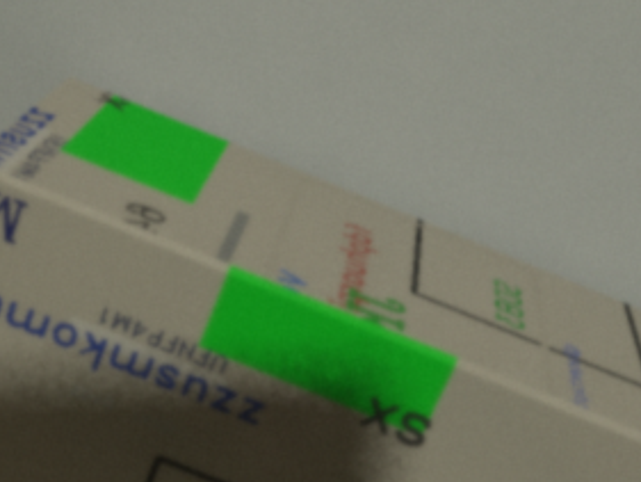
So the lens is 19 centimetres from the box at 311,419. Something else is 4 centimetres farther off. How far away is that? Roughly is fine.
23 centimetres

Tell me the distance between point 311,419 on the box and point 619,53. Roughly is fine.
8 centimetres

